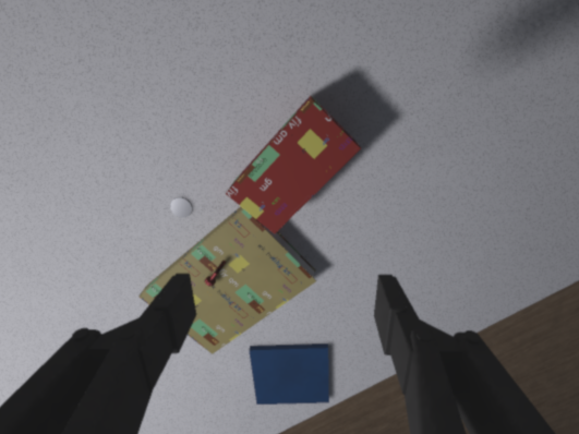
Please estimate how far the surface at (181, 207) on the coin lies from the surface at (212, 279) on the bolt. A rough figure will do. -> 0.09 m.
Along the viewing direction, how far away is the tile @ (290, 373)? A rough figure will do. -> 0.45 m.
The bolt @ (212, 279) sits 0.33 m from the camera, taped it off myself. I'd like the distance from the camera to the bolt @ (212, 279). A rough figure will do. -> 0.33 m.
